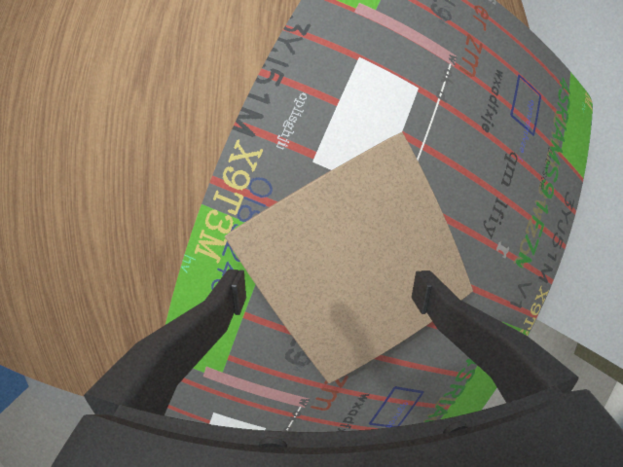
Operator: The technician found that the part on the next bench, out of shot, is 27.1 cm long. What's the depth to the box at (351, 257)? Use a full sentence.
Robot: The box at (351, 257) sits 22.2 cm from the camera.
